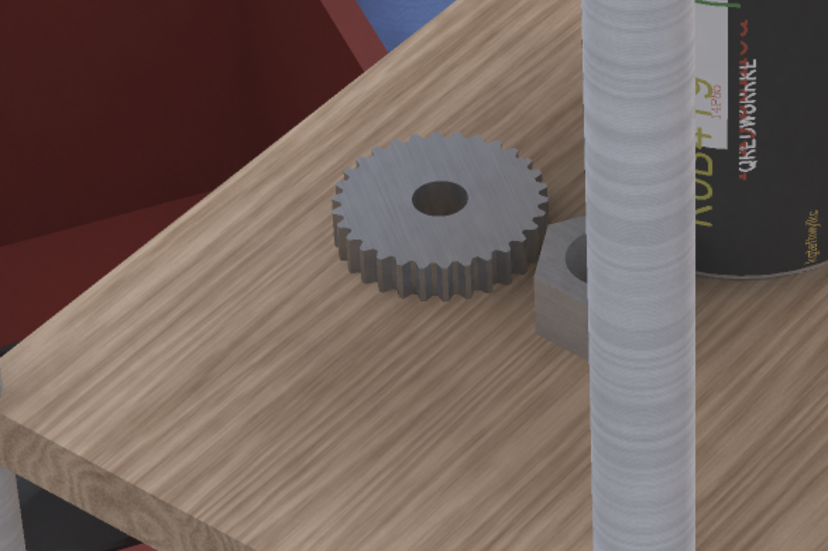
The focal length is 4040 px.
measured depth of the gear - 92.4 centimeters
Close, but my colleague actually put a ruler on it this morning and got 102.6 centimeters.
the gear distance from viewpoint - 102.6 centimeters
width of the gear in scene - 5.5 centimeters
